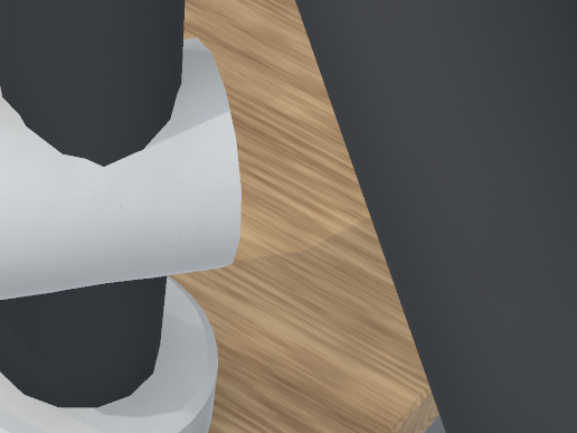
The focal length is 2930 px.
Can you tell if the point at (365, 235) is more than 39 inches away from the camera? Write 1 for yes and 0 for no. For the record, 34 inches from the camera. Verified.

0

